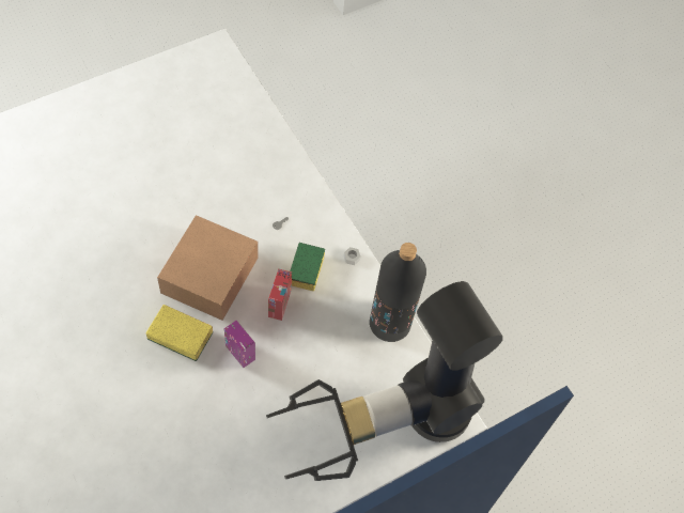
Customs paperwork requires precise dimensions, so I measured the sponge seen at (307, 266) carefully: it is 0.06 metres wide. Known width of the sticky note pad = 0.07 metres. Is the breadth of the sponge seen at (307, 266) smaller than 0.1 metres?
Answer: yes
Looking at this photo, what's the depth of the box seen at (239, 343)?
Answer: That's 2 metres.
